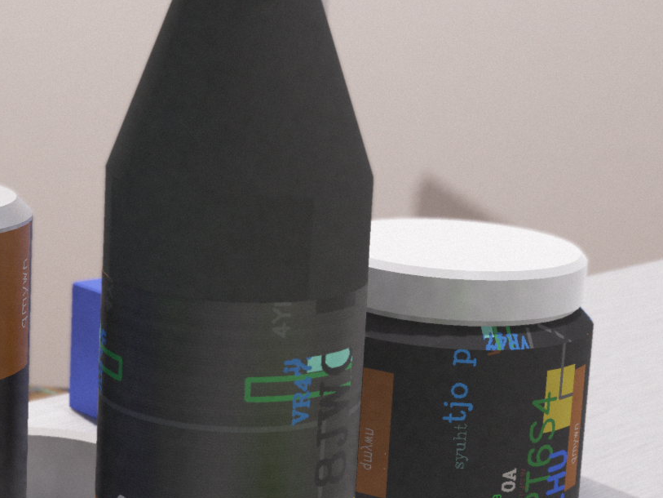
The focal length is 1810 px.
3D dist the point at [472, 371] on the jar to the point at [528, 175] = 2.912m.
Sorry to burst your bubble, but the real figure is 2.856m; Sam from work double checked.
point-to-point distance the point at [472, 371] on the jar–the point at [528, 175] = 2.856m.
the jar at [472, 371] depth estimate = 0.467m.
